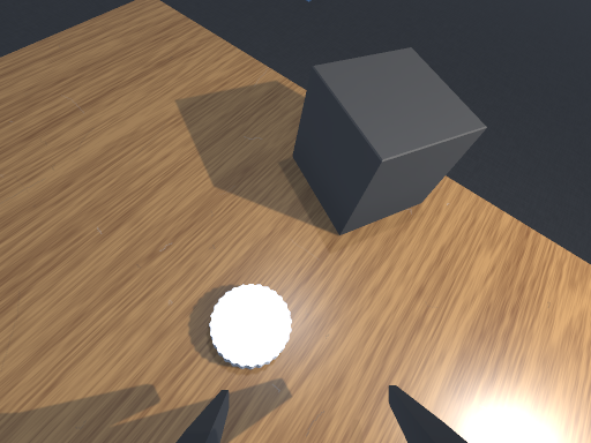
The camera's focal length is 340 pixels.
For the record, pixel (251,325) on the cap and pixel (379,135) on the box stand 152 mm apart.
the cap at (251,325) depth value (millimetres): 229
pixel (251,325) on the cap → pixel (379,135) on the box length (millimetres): 152
